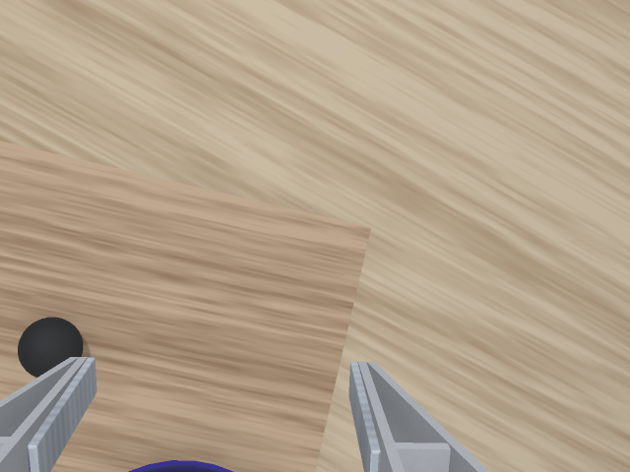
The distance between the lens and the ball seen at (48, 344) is 0.39 m.
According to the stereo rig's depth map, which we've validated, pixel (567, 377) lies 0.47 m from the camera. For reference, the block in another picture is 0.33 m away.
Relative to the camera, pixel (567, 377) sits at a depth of 0.47 m.
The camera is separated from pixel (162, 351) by 0.44 m.
